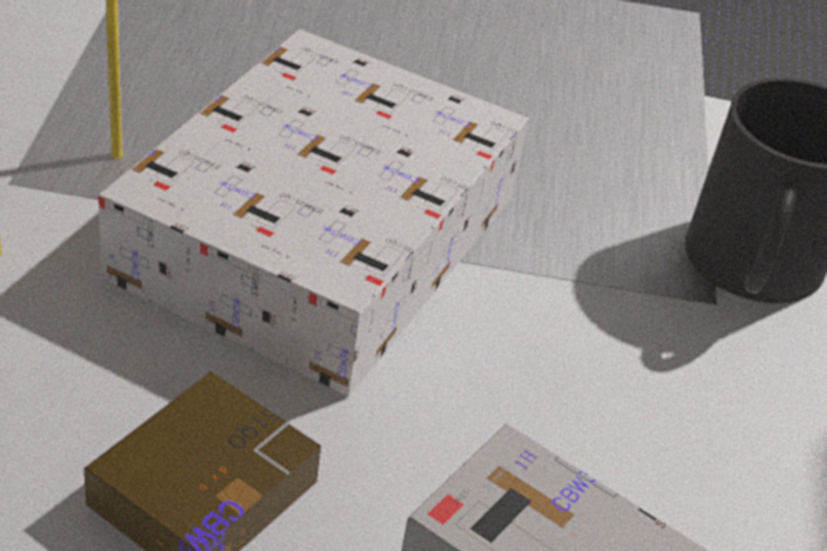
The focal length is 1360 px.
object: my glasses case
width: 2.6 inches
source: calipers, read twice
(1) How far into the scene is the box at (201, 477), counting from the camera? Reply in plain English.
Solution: The camera is separated from the box at (201, 477) by 25.2 inches.
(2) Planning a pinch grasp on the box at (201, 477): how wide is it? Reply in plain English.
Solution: Edge to edge, the box at (201, 477) spans 3.7 inches.
